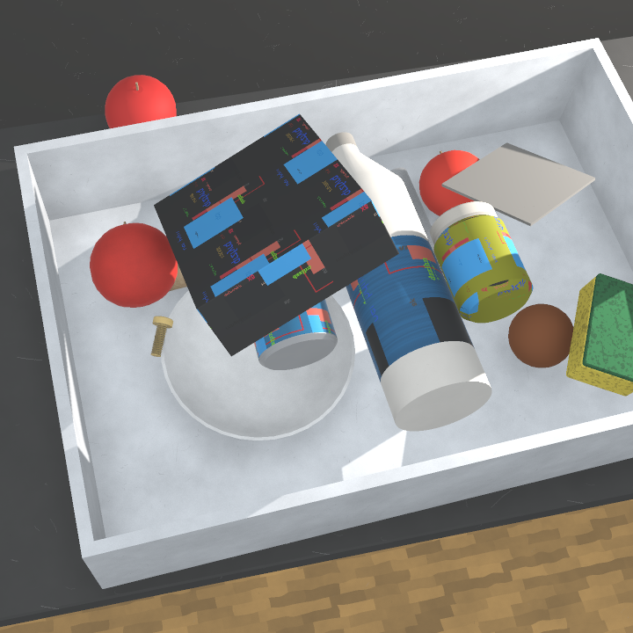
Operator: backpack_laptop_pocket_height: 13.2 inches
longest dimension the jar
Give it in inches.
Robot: About 4.2 inches.
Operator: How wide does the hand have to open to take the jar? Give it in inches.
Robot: roughly 2.6 inches
